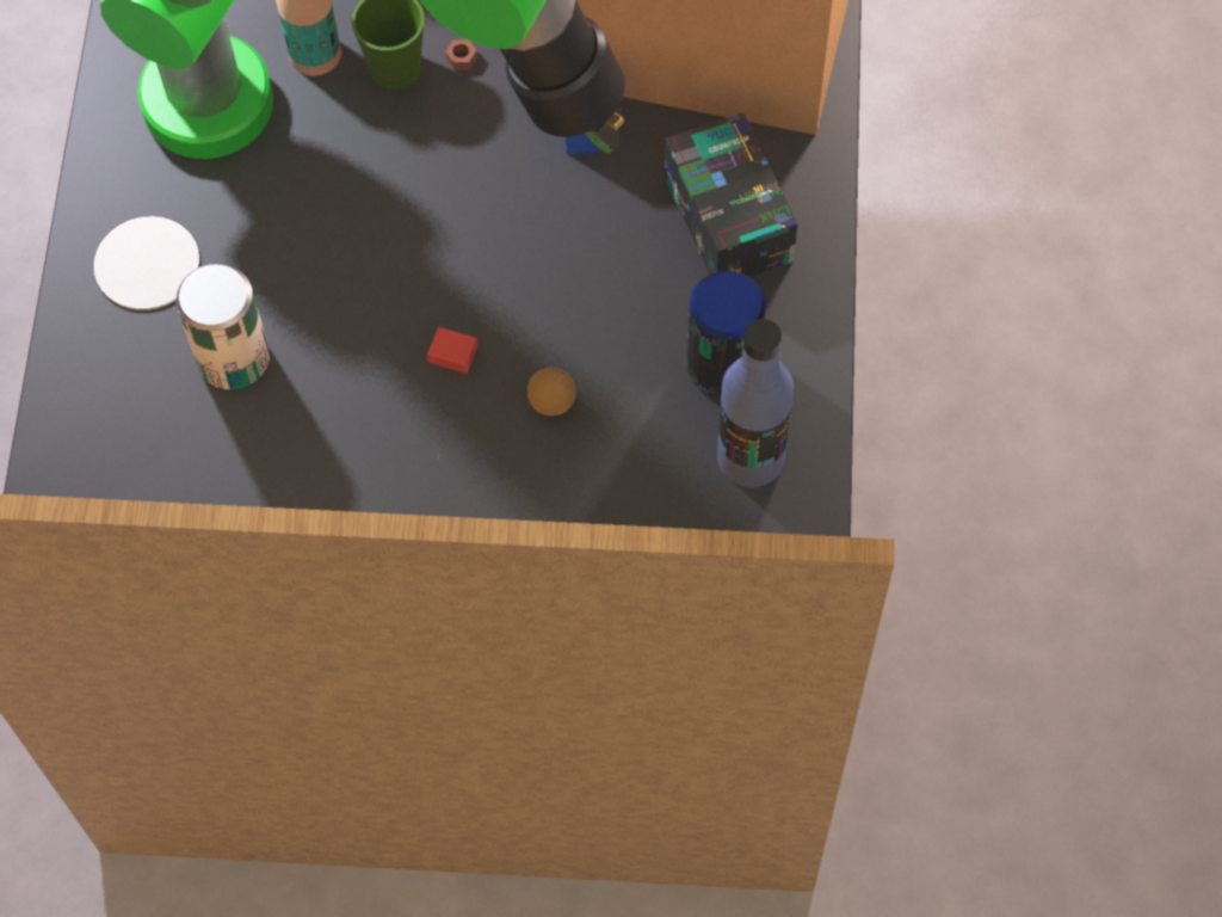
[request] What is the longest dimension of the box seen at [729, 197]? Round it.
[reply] Around 14 cm long.
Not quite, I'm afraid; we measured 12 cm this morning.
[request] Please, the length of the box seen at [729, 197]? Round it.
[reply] It's 12 cm.
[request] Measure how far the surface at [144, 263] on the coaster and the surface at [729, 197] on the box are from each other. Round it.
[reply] I get 45 cm.
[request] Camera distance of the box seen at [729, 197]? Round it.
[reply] The camera is 186 cm from the box seen at [729, 197].
